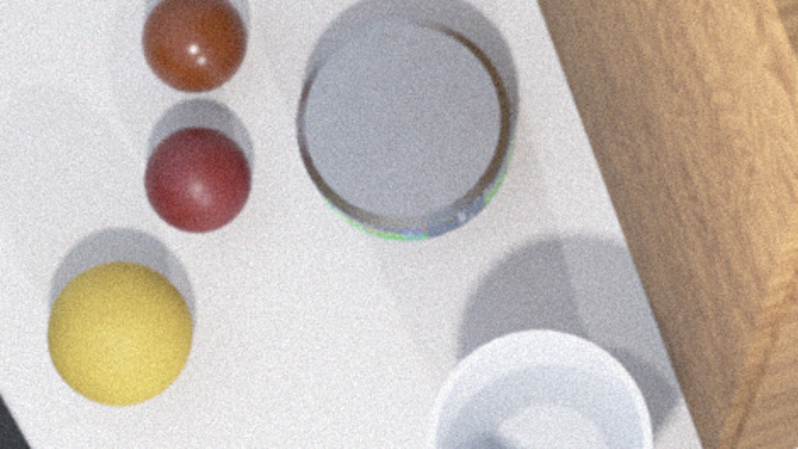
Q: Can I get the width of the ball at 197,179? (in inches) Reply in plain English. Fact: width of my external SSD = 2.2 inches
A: 1.6 inches
